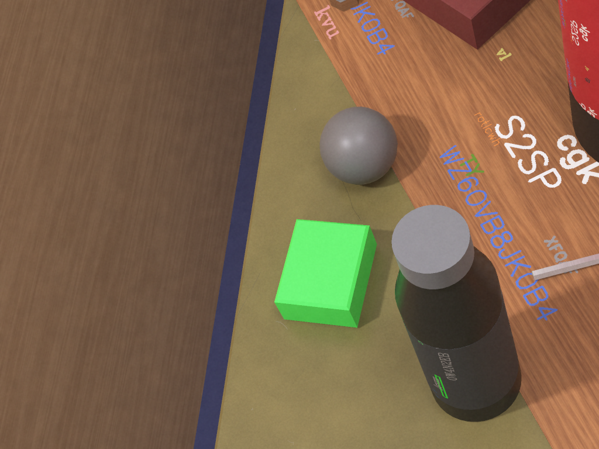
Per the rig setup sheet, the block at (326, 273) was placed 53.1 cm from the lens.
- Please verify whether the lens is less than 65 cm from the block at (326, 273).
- yes
